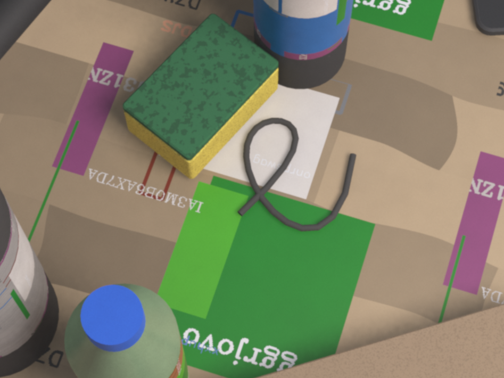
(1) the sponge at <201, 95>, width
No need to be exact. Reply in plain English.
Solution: The sponge at <201, 95> has a width of 6 cm.
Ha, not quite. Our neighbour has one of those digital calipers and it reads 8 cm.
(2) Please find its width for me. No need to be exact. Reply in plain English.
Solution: For the sponge at <201, 95>, the width is 8 cm.
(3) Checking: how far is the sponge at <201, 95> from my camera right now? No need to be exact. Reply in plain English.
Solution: The sponge at <201, 95> sits 94 cm from the camera.
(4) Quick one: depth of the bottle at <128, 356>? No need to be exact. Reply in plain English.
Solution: The camera sees the bottle at <128, 356> at a depth of 76 cm.
